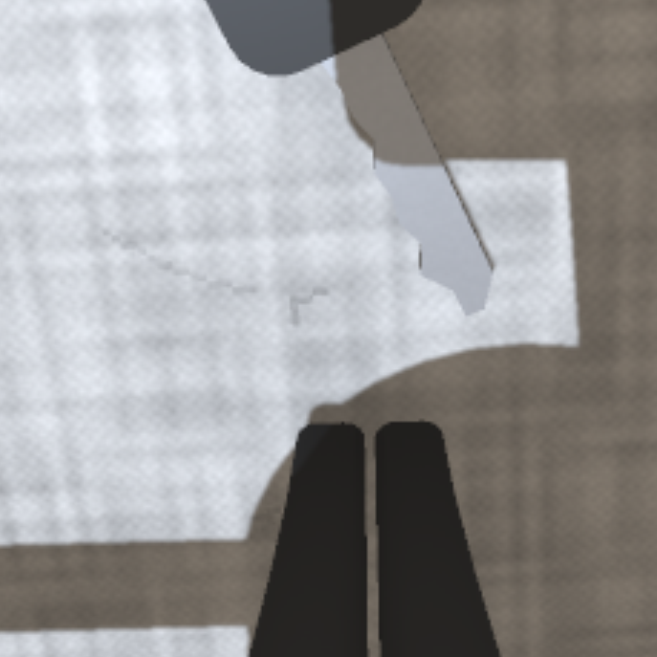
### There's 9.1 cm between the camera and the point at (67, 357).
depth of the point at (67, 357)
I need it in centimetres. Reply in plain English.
It's 9.1 cm away.

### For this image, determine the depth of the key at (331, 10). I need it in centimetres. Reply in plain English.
It's 7.6 cm away.

